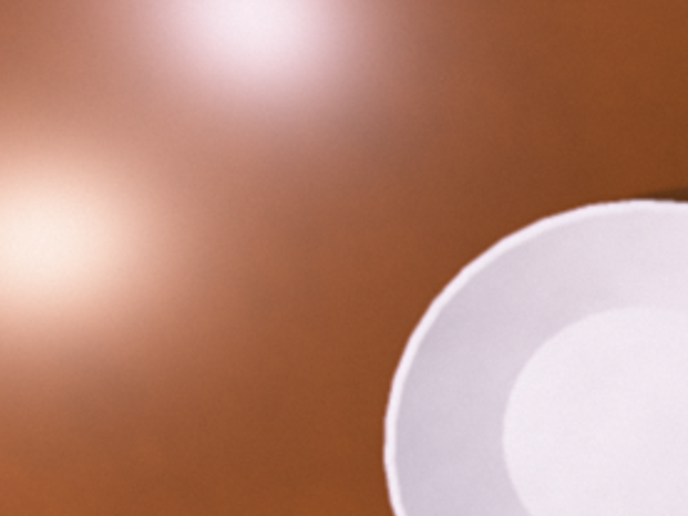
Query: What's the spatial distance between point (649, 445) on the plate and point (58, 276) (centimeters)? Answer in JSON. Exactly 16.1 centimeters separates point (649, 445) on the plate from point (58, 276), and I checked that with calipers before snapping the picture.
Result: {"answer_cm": 16.1}
